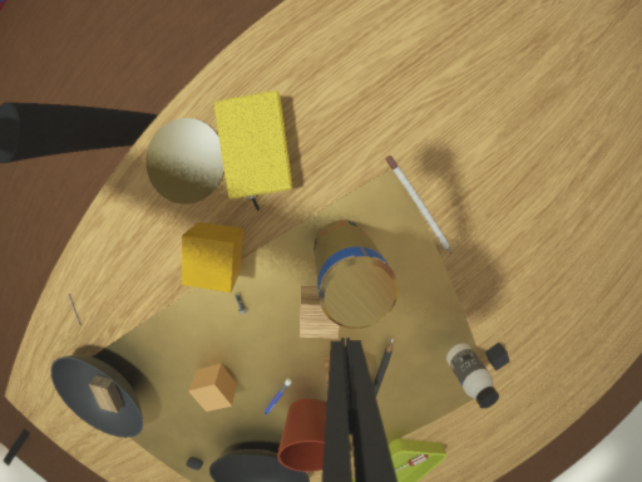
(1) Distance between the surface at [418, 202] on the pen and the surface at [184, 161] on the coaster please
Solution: The distance is about 26.7 cm.
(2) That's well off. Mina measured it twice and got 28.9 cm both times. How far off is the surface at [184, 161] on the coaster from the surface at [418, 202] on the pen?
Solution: 28.9 cm
